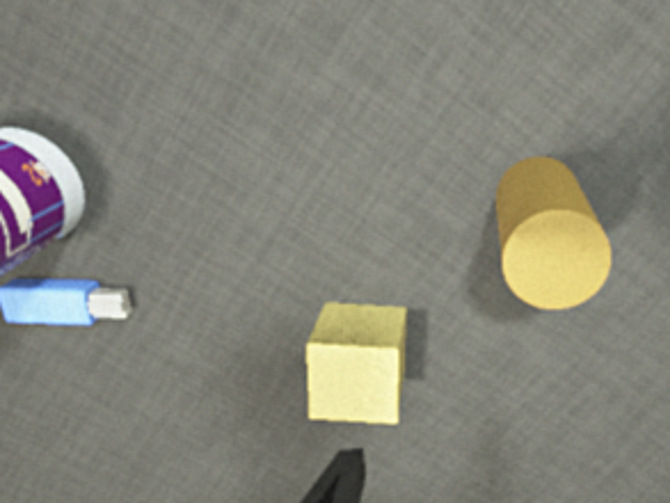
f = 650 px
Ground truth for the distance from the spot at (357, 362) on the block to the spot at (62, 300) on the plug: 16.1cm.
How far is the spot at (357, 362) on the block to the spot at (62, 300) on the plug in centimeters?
16.1 cm
